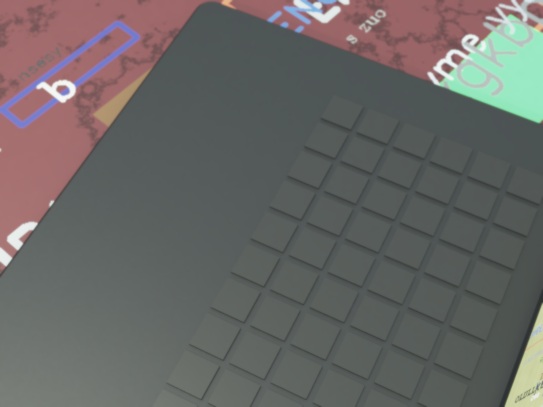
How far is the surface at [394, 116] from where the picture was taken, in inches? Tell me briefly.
Its depth is about 17.6 inches.
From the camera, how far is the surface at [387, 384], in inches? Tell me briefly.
Maybe 14.6 inches.
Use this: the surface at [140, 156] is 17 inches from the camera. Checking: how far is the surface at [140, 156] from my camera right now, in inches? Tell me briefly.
It's 17 inches, as stated.
